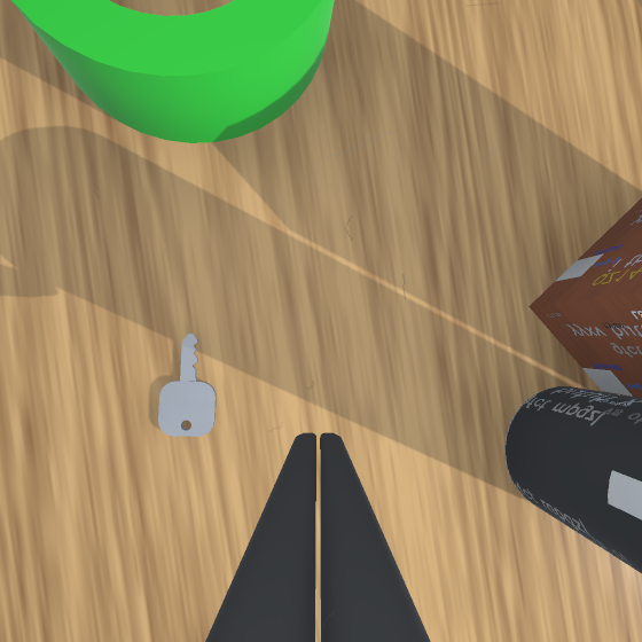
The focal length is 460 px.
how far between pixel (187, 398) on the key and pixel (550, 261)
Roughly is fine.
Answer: Approximately 16 cm.
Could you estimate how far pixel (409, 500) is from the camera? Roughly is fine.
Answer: Approximately 19 cm.
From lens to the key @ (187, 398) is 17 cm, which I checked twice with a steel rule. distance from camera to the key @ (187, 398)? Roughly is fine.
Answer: 17 cm.
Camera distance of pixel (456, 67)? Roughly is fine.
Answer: Approximately 19 cm.
